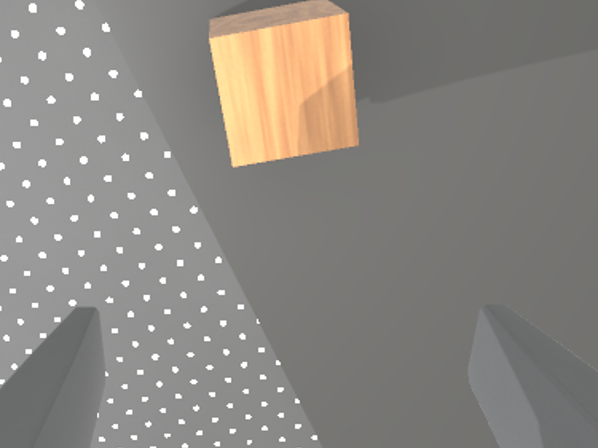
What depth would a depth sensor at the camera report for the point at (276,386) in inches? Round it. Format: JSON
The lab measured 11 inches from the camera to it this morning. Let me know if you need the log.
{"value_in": 11}
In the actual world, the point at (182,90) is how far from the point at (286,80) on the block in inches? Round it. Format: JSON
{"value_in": 2}
